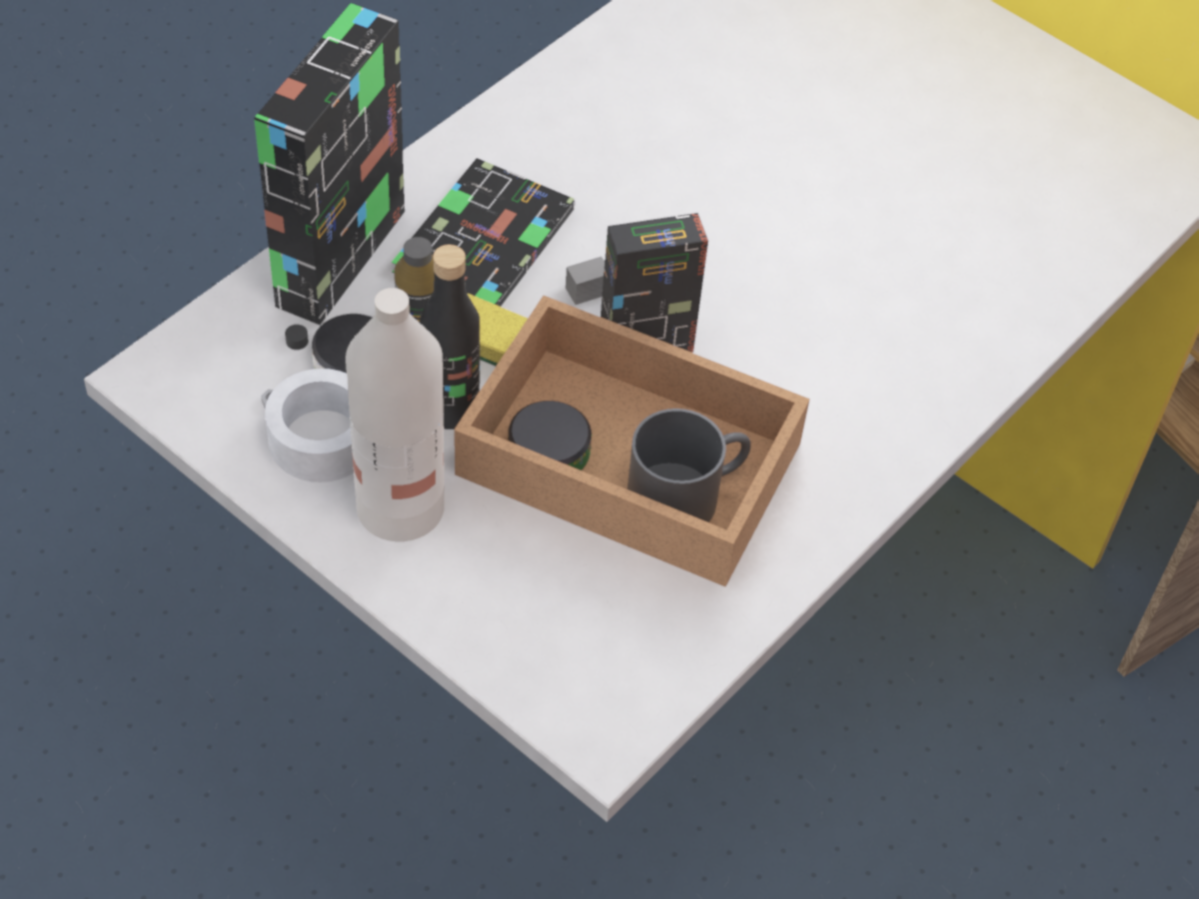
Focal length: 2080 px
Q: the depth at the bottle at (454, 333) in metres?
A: 2.03 metres or so.
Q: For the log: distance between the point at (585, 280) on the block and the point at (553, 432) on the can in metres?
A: Approximately 0.21 metres.
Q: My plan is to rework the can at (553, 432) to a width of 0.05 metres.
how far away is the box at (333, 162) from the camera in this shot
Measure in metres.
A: 2.09 metres or so.
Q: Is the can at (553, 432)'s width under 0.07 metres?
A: No
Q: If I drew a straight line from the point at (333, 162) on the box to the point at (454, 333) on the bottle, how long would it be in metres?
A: Looks like 0.22 metres.
